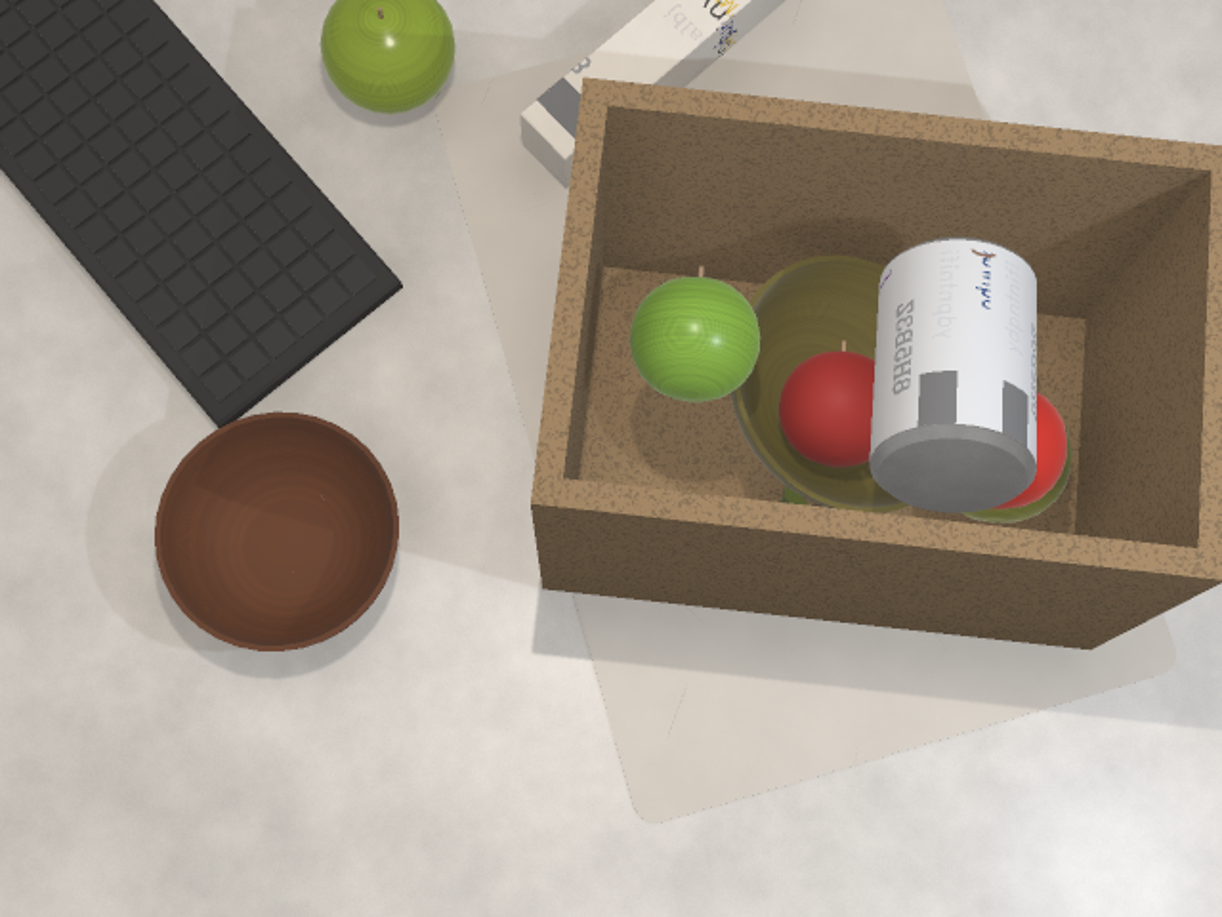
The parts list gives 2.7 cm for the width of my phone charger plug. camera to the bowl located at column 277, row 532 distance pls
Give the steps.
Real span ≈ 12.6 cm
Endpoints: (155, 532), (398, 532)
Span in pixels = 398 − 155 = 243 px
Focal length ≈ 1850 px
Depth = focal length × real span / span in pixels = 1850 × 12.6 / 243 = 95.9 cm
